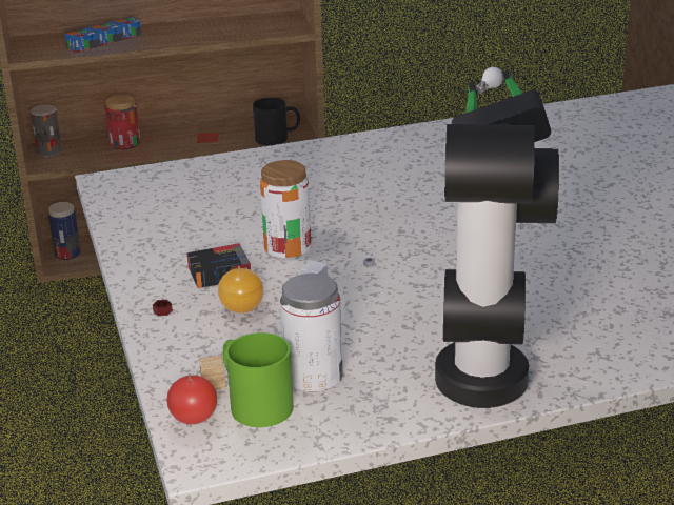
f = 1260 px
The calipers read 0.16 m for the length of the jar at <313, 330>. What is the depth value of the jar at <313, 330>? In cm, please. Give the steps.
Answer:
Physical size ≈ 16.0 cm (from the question)
Opposite edges: (309, 273), (313, 391)
Apparent size = √((313 - 309)² + (391 - 273)²) = 118 px
Distance from the camera = focal length × physical size / apparent size = 1260 × 16.0 / 118 = 170.8 cm
